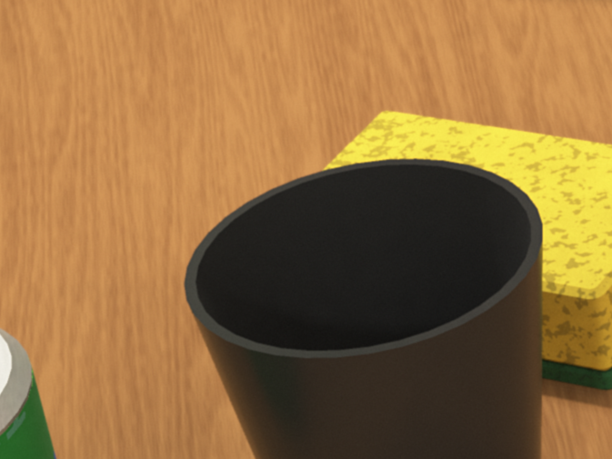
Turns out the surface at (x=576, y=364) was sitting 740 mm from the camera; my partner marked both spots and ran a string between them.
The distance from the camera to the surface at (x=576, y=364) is 740 mm.
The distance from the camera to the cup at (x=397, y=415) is 653 mm.
